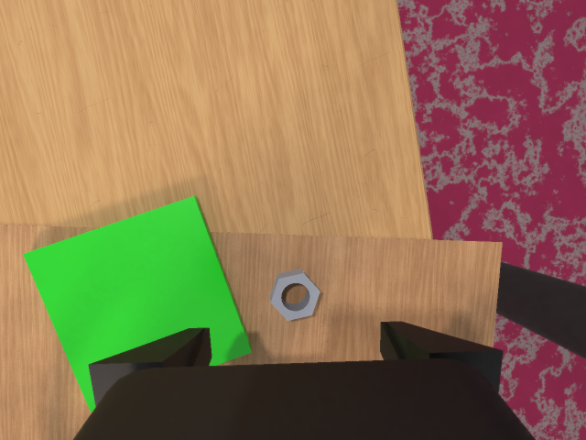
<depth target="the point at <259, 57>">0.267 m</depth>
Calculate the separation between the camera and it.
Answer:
0.267 m
